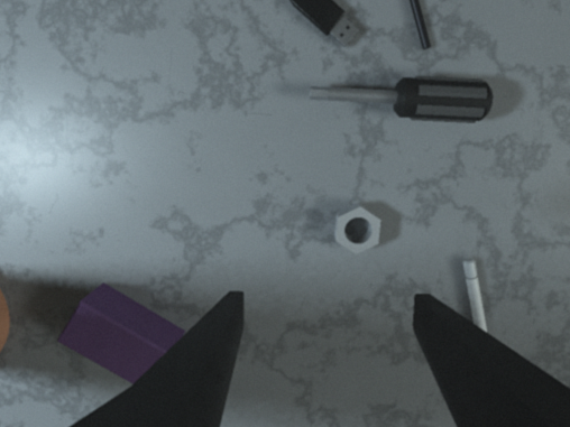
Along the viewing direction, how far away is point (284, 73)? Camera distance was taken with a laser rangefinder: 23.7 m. I think there's been a mix-up: it looks like 23.7 cm, not 23.7 m.
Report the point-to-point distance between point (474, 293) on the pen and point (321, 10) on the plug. Roughly 19.4 cm.
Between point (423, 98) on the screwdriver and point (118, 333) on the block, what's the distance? It's about 22.1 cm.
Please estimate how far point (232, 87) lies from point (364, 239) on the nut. I get 12.1 cm.
